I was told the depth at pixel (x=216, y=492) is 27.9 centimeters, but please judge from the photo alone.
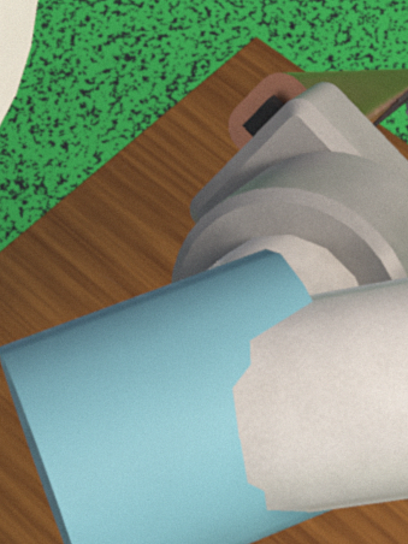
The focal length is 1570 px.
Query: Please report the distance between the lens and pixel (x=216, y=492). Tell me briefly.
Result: The distance between the lens and pixel (x=216, y=492) is 32.7 centimeters.
